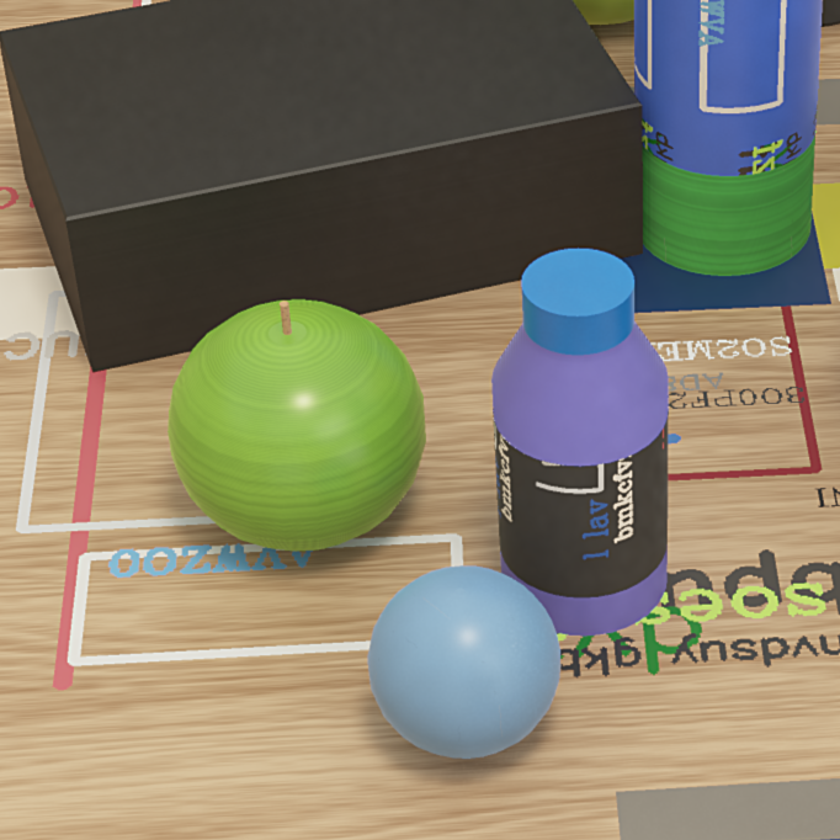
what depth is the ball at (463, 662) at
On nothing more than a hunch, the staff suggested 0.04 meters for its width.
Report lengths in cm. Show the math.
Physical size ≈ 5.1 cm
Opposite edges: (378, 704), (550, 618)
Size in the image = √((550 − 378)² + (704 − 618)²) = 192 px
Focal length ≈ 2720 px
Depth = focal length × physical size ÷ size in the image = 2720 × 5.1 ÷ 192 = 72.2 cm
